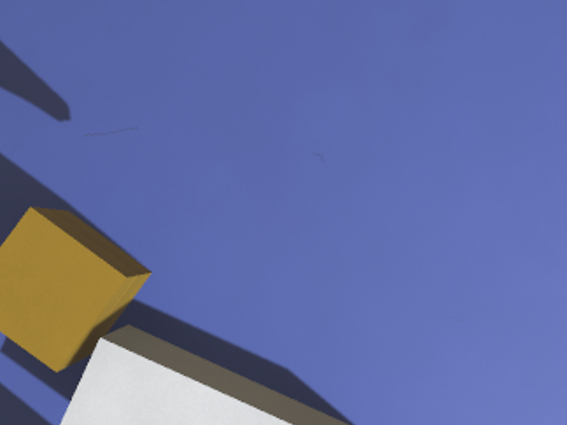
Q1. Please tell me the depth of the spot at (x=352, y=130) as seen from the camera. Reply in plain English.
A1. Measured from the camera, the spot at (x=352, y=130) is 26.1 cm away.

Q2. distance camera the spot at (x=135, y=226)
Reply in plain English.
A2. The scene depth at the spot at (x=135, y=226) is 26.3 cm.

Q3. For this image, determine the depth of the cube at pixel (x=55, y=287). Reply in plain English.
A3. The cube at pixel (x=55, y=287) sits 22.9 cm from the camera.

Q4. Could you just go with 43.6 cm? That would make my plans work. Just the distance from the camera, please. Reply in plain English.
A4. The scene depth at the cube at pixel (x=55, y=287) is 22.9 cm.

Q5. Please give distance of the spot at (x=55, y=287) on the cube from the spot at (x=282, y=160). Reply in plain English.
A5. The 3D distance between the spot at (x=55, y=287) on the cube and the spot at (x=282, y=160) comes to 8.3 cm.

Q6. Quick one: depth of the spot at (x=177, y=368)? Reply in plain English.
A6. The distance from the camera to the spot at (x=177, y=368) is 23.2 cm.

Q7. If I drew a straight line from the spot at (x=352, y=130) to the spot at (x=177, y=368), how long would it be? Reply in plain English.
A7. Straight-line distance, the spot at (x=352, y=130) to the spot at (x=177, y=368): 9.6 cm.

